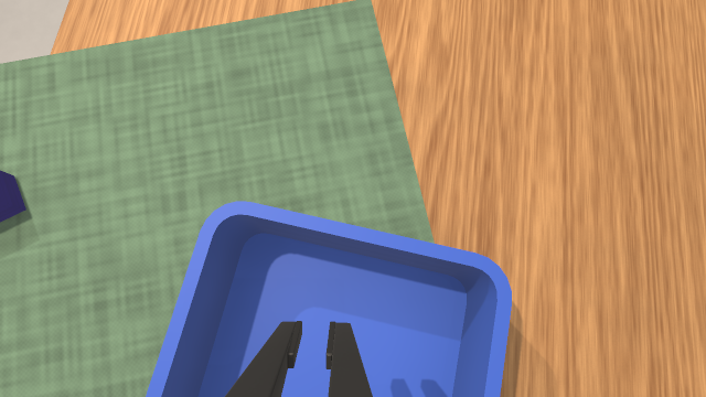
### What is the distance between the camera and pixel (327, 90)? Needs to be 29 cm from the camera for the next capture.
26.1 cm

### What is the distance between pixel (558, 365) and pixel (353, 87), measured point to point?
19.8 cm

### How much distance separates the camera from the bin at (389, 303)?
22.5 cm

